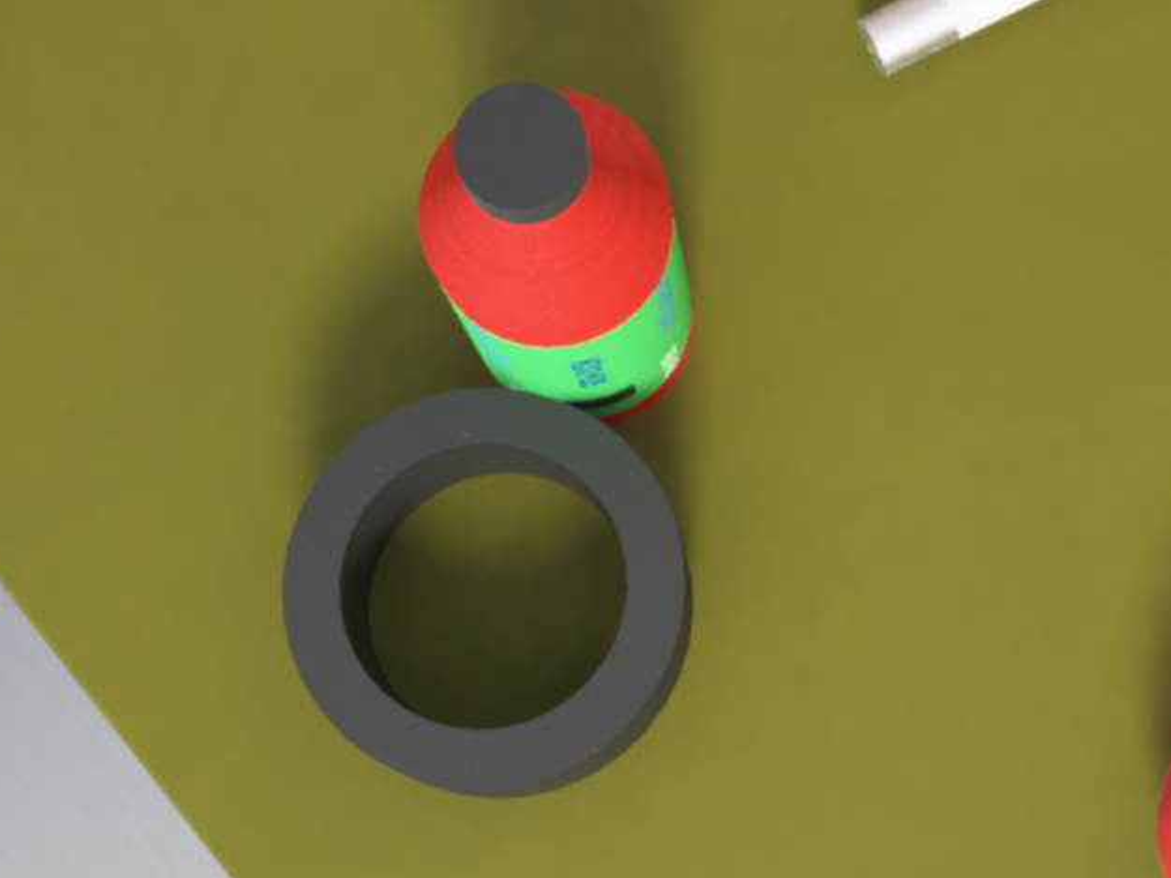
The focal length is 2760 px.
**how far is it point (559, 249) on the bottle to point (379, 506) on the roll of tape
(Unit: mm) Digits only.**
136

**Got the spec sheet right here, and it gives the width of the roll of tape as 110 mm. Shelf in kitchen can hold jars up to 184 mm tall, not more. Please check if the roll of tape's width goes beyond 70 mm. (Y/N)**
Y

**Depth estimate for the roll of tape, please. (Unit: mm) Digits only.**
746

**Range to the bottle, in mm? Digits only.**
642

